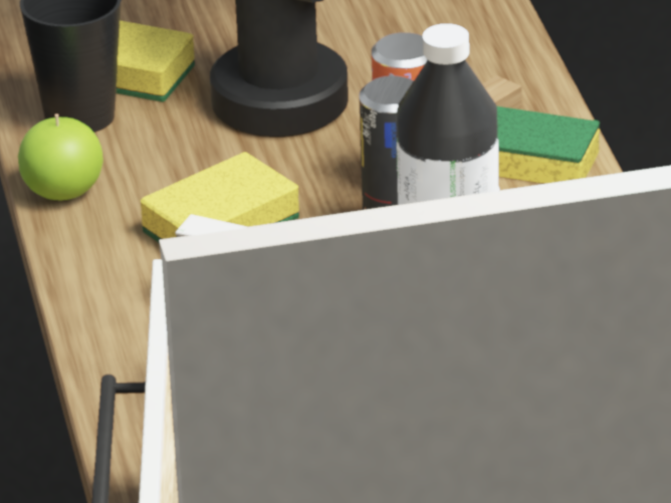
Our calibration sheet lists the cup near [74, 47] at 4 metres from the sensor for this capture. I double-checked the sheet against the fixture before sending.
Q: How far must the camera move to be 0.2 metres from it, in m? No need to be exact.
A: 3.8 metres
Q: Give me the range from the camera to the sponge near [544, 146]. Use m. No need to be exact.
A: Approximately 4 metres
